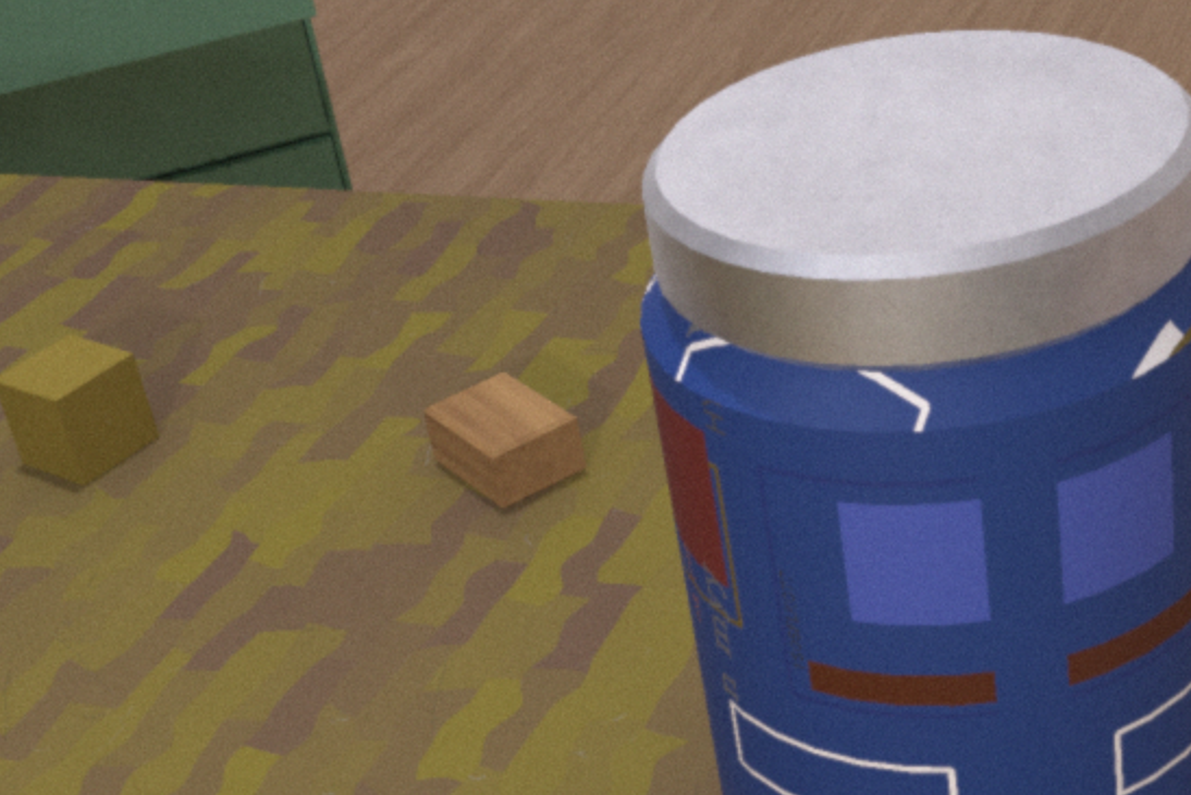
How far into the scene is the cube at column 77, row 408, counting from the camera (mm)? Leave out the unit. 461
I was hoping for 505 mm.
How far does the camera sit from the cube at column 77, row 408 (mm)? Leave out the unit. 461
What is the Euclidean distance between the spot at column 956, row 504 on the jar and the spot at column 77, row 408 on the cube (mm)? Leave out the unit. 262
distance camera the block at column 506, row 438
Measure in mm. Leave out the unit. 429
